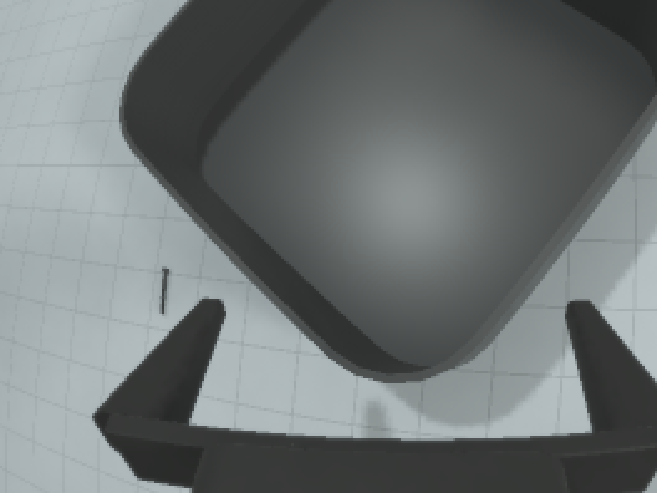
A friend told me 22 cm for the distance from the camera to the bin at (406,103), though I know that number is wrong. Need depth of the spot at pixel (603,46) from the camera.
24.6 cm
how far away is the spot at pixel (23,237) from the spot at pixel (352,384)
27.1 cm
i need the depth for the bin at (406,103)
27.9 cm
